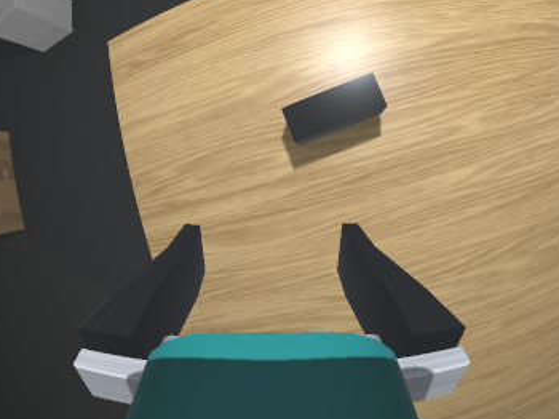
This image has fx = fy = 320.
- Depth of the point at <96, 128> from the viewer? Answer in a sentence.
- The depth is 113.6 centimetres.
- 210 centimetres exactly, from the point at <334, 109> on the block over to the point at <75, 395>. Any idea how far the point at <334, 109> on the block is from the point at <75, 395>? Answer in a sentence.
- I'll go with the given 210 centimetres.
